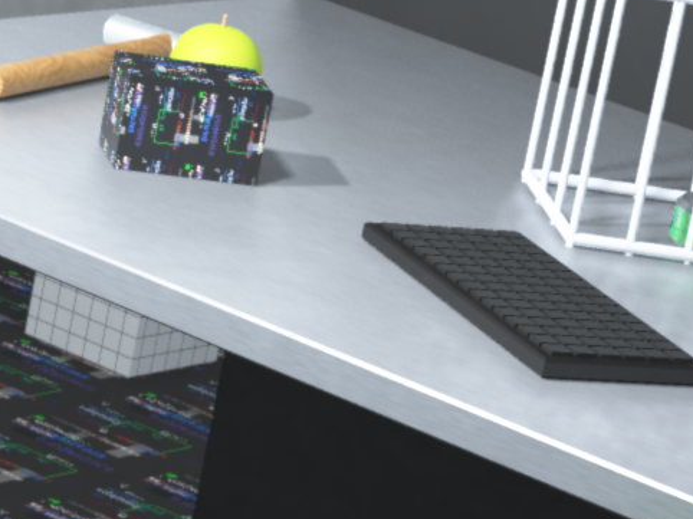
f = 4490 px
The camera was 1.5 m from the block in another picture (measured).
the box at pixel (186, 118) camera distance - 3.36 m
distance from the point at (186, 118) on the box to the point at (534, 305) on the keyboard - 0.35 m
